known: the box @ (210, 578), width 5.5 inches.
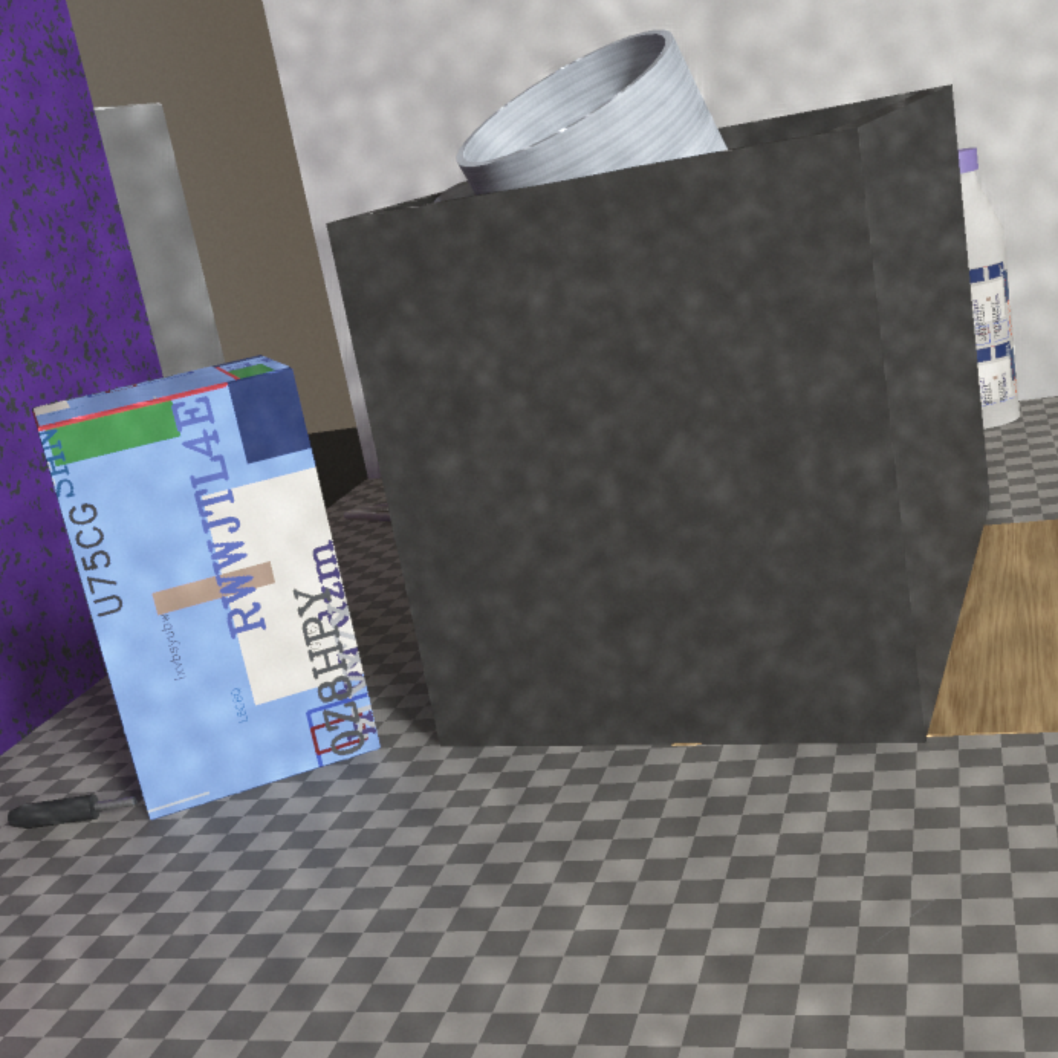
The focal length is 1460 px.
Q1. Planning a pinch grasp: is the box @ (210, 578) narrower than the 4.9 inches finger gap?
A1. Nope

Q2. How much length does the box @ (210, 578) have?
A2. 9.5 inches

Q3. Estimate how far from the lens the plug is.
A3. 33.6 inches

